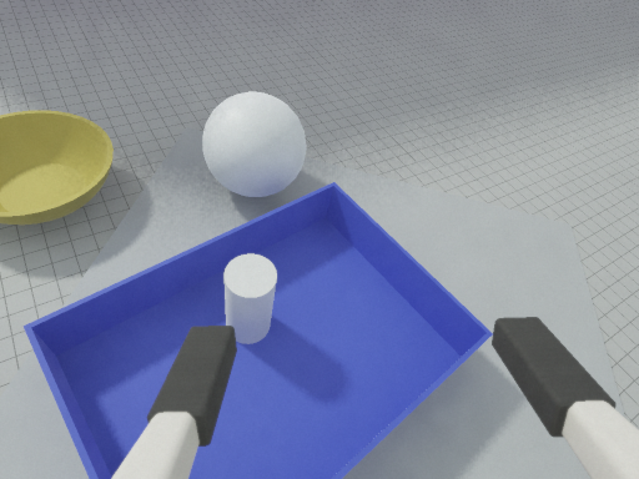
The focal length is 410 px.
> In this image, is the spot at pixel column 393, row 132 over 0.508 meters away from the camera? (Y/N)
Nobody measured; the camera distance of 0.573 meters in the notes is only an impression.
N
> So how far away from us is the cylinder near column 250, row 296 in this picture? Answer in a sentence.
The distance between the lens and the cylinder near column 250, row 296 is 0.177 meters.
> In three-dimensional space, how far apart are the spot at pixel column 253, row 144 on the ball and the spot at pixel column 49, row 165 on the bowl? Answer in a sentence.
Between the spot at pixel column 253, row 144 on the ball and the spot at pixel column 49, row 165 on the bowl, the distance is 0.146 meters.
